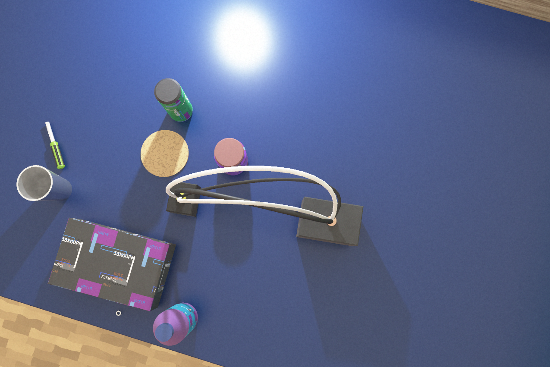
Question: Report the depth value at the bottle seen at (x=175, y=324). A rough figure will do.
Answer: roughly 83 cm

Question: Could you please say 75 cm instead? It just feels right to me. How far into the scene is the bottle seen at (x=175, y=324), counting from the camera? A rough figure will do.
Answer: roughly 83 cm

